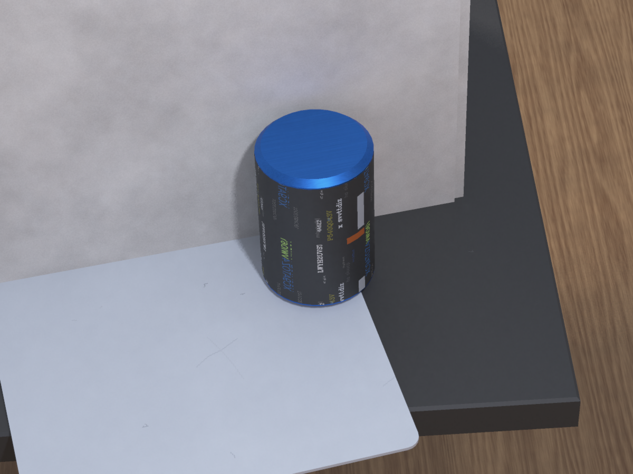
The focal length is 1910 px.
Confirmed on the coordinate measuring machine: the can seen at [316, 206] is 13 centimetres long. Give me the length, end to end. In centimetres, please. 13 centimetres.
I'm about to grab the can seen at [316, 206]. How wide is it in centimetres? 7.5 centimetres.
